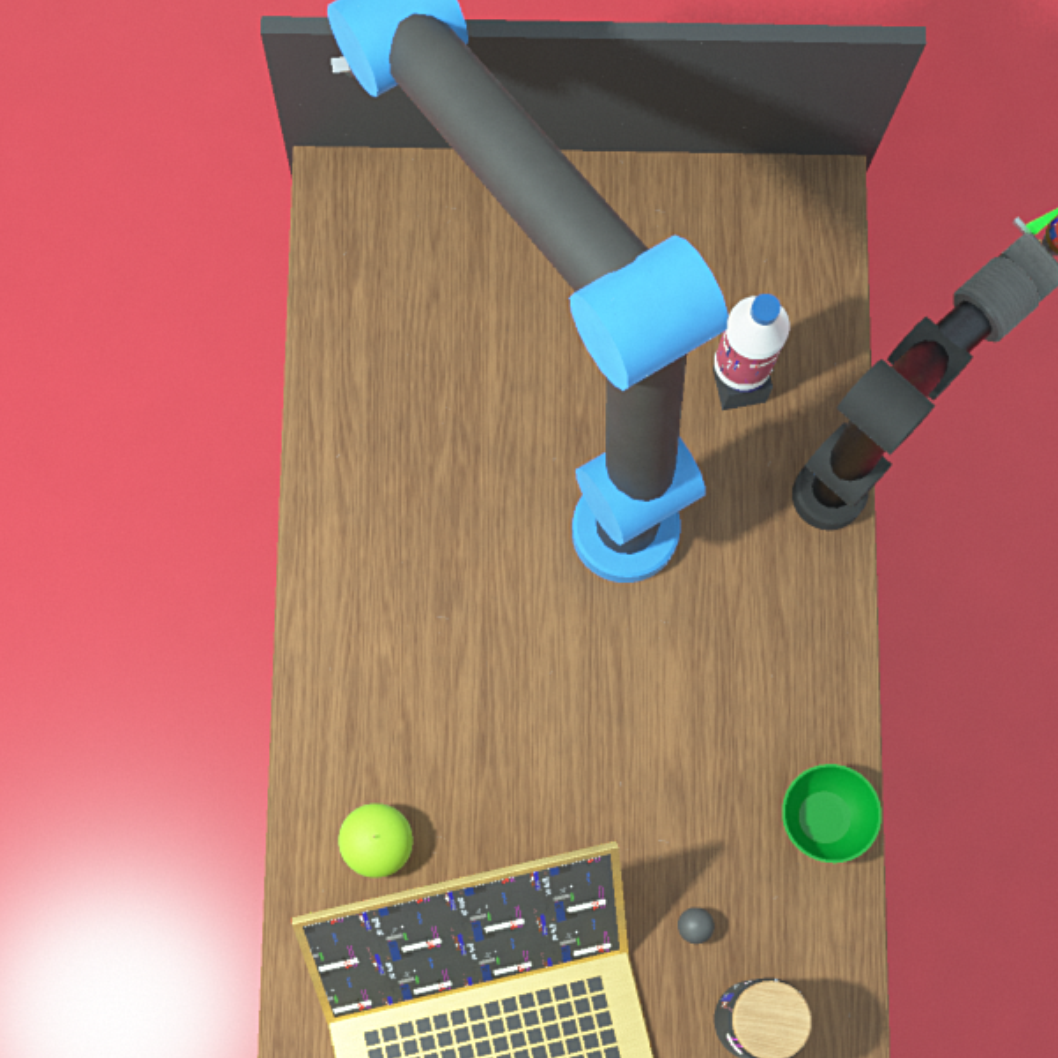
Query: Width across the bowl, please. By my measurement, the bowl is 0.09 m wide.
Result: 0.09 m
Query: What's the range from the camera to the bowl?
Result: 1.7 m
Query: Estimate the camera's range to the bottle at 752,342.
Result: 1.62 m
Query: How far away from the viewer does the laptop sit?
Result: 1.66 m
